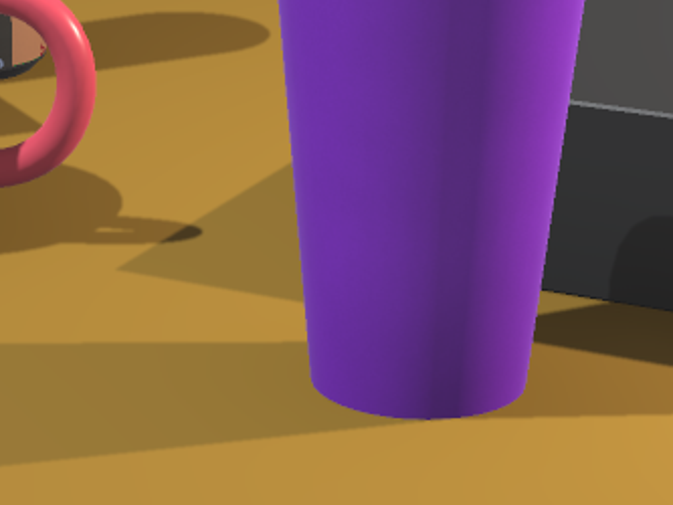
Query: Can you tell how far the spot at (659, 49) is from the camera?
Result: It's 71 cm away.
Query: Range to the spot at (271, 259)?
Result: I'd estimate 69.8 cm.
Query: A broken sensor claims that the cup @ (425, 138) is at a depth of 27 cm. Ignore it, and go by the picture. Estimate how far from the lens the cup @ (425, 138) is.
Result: 57.4 cm, roughly.
